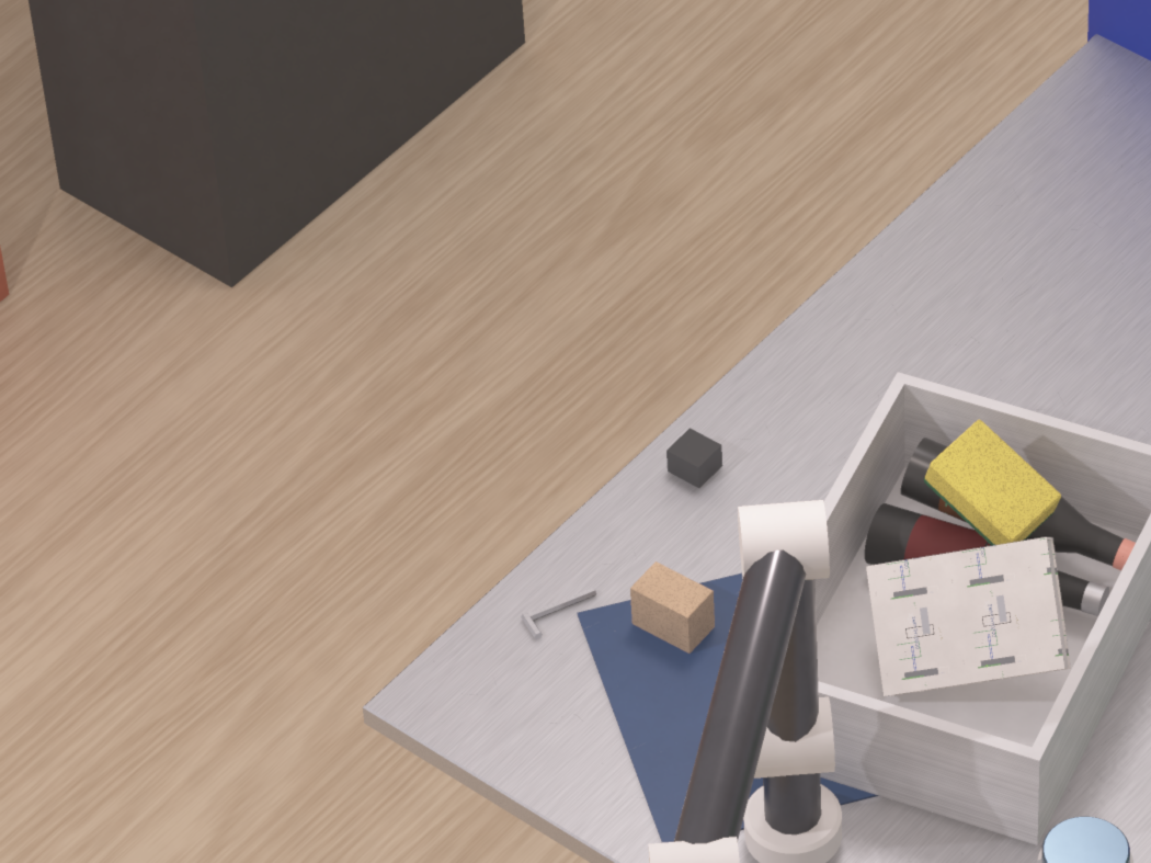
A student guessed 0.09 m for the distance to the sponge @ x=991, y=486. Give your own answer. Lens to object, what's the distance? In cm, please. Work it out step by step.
Actual size: about 11.2 cm
Edge pixels: (948, 447), (1036, 529)
Size in pixels = sqrt((1036 - 948)^2 + (529 - 447)^2) = 120 px
Focal length: about 5160 px
Distance from the camera = focal length * actual size / size in pixels = 5160 * 11.2 / 120 = 481.6 cm
